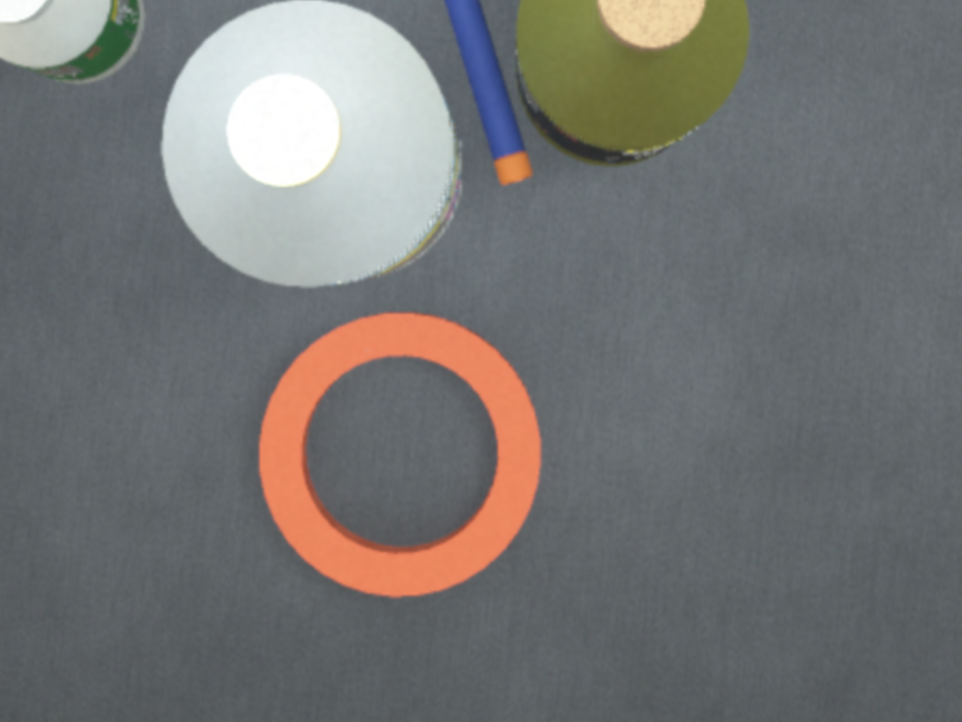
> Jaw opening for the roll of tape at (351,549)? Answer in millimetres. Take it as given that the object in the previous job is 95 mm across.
107
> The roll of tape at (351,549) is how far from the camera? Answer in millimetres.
990
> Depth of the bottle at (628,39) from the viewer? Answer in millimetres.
725
